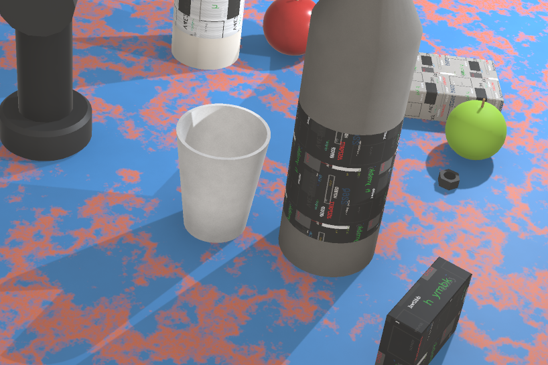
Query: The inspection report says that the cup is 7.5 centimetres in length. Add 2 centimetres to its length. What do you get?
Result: 9.5 centimetres
